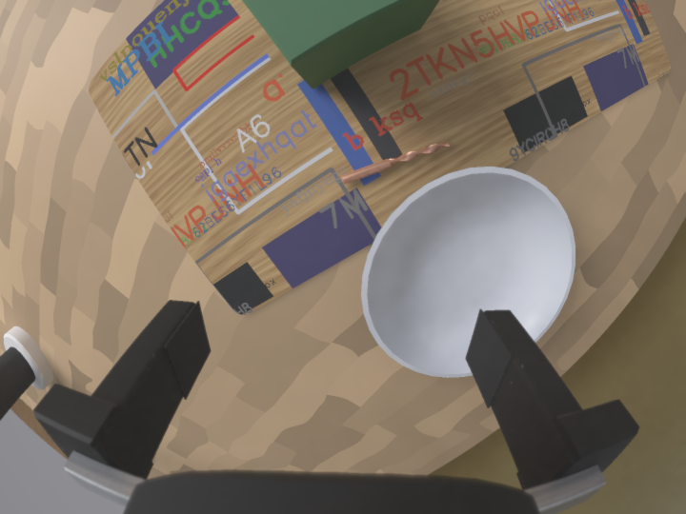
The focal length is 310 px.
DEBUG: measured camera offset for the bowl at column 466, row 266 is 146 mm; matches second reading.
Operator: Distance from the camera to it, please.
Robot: 146 mm
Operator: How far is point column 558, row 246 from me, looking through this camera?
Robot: 126 mm
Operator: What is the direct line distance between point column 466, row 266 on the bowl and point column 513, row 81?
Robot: 94 mm
